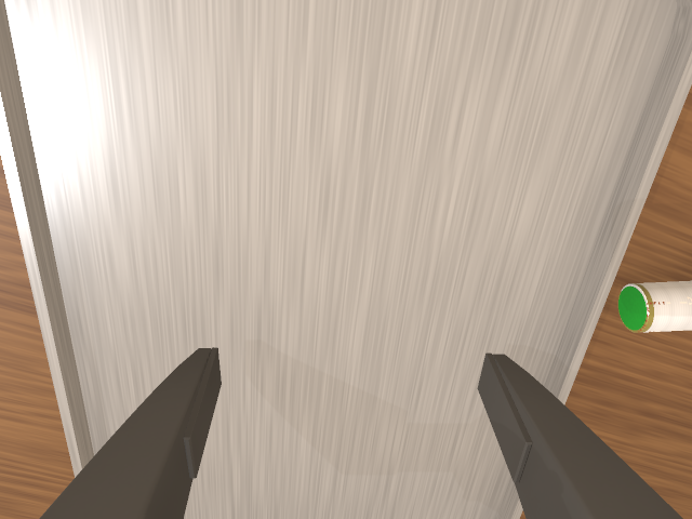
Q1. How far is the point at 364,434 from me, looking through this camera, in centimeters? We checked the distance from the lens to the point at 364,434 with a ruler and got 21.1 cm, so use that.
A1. I'll go with the given 21.1 cm.

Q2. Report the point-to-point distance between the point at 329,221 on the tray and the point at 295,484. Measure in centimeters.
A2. It comes to 13.2 cm.

